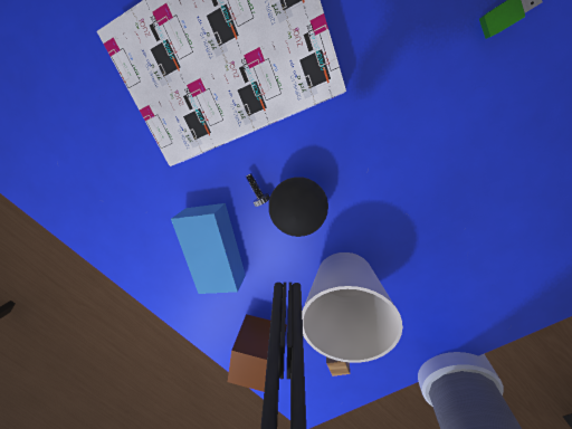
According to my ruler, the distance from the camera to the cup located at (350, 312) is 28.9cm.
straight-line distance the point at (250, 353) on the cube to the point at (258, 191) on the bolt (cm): 18.6
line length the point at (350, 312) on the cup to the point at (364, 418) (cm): 203.9
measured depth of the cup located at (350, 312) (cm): 28.9
